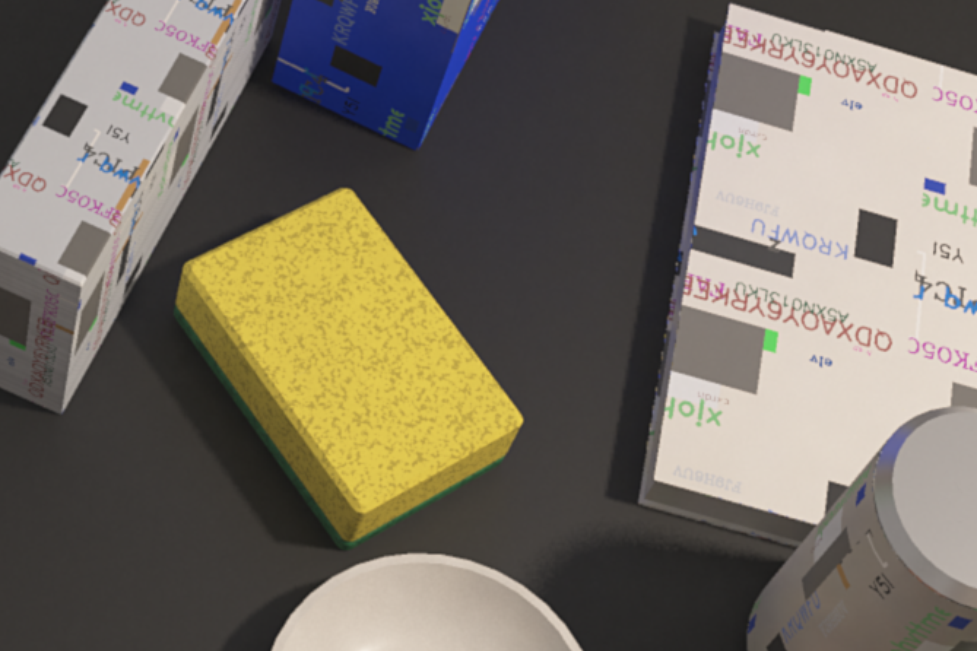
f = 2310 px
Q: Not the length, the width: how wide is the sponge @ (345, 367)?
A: 0.072 m
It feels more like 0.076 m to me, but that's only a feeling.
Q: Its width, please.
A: 0.072 m
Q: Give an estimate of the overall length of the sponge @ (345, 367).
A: 0.108 m
